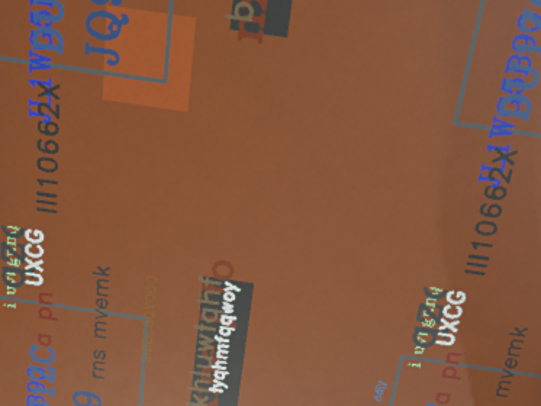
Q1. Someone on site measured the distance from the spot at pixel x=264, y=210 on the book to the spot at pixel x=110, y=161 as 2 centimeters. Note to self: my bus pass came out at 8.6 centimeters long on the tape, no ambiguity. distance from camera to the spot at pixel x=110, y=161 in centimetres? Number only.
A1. 8.1

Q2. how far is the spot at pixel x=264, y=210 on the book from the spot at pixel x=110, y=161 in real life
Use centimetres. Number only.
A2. 2

